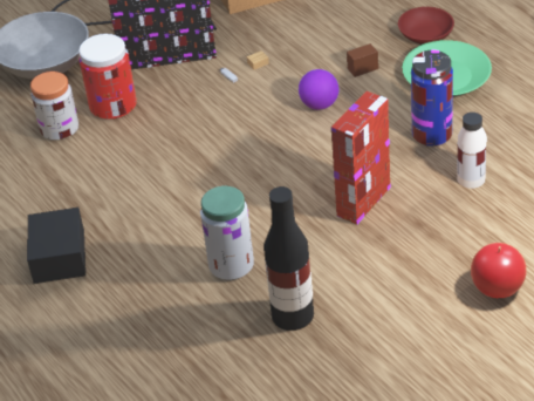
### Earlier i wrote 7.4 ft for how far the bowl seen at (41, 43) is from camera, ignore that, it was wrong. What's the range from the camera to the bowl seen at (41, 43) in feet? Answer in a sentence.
The camera is separated from the bowl seen at (41, 43) by 7.8 ft.

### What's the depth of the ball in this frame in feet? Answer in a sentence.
The camera depth at the ball is 7.2 ft.

